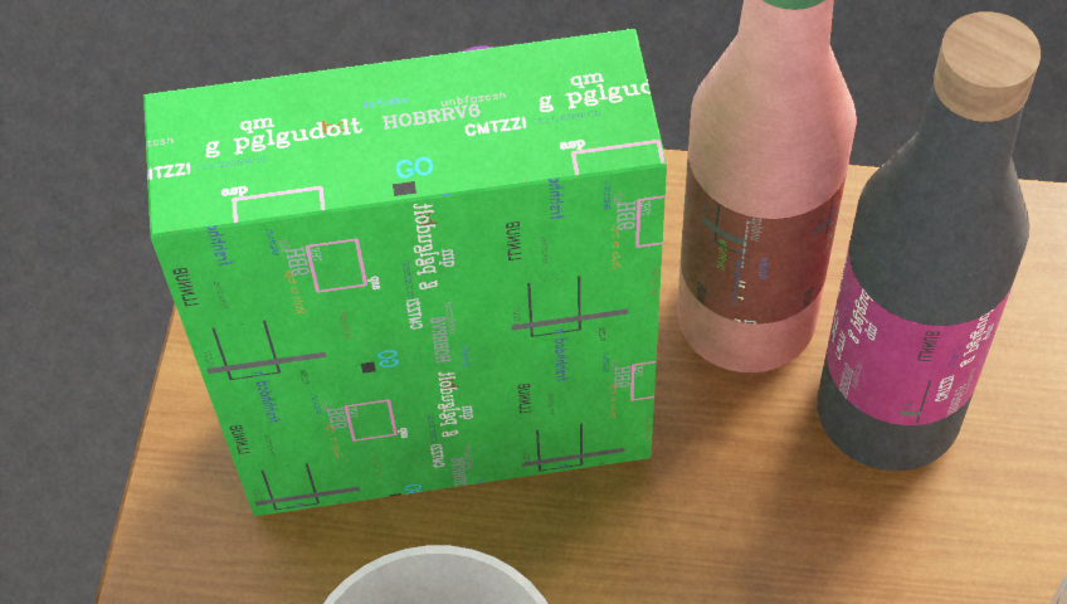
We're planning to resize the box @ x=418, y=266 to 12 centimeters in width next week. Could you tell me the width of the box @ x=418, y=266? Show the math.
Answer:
Distance from the camera ≈ 61.5 cm
Opposite edges: (178, 308), (661, 243)
Apparent size = √((661 - 178)² + (308 - 243)²) = 487 px
Focal length ≈ 1850 px
Physical size = distance from the camera × apparent size / focal length = 61.5 × 487 / 1850 = 16.2 cm
